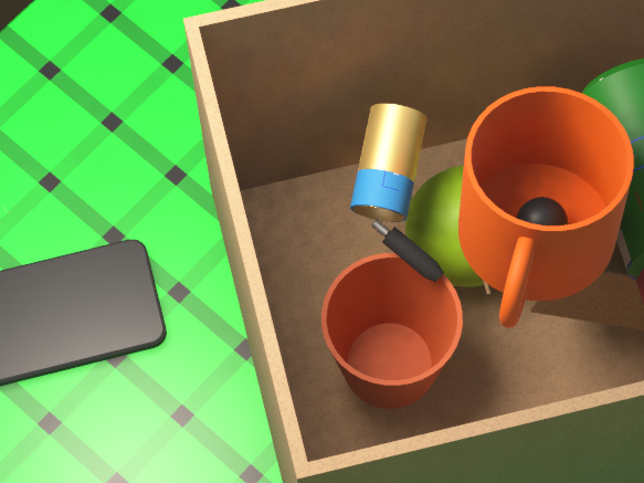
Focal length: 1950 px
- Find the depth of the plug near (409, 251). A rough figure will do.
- 111 cm.
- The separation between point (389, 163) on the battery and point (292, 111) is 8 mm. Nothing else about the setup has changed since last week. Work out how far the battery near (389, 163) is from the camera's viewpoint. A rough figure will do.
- 110 cm.
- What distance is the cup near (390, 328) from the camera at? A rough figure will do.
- 119 cm.
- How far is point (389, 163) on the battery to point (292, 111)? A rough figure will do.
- That 8 mm doesn't fit this picture. I'd estimate 8 cm.
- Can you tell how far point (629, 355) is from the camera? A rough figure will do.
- 119 cm.
